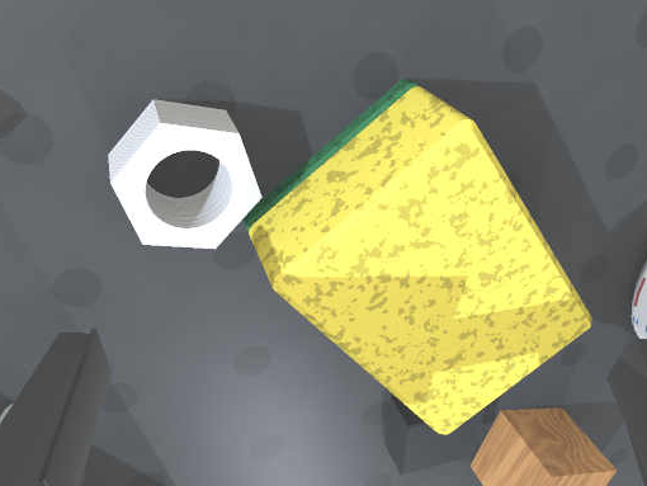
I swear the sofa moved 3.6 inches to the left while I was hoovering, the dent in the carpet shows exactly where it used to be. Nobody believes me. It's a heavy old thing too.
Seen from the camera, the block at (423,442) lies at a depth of 9 inches.
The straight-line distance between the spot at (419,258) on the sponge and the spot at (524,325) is 2 inches.
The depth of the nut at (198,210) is 6.1 inches.
